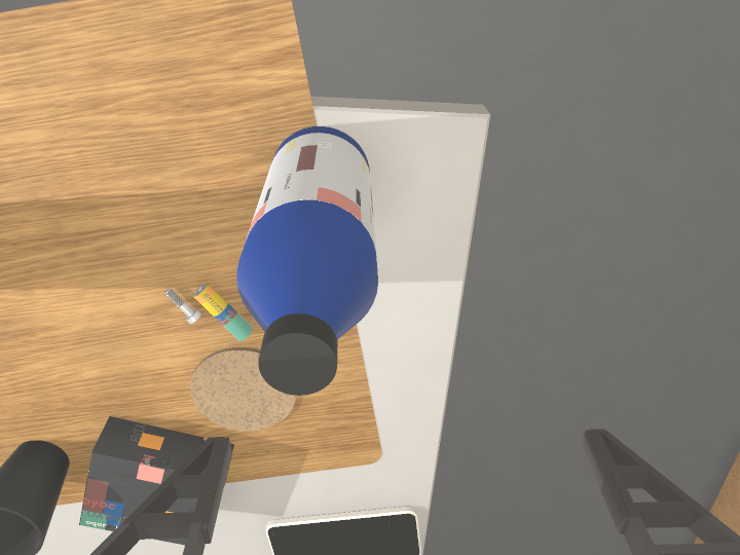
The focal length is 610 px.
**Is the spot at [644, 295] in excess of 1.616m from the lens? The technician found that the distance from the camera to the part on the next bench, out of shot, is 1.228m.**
no

